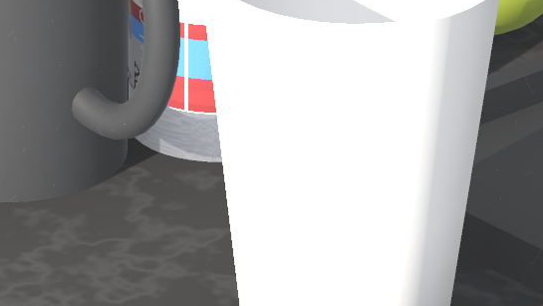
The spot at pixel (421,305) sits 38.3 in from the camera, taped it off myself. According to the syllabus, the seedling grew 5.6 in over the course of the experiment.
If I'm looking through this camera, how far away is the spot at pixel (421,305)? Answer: According to the information above, 38.3 in.
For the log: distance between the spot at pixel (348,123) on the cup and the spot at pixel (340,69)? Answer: Straight line: 0.5 in.
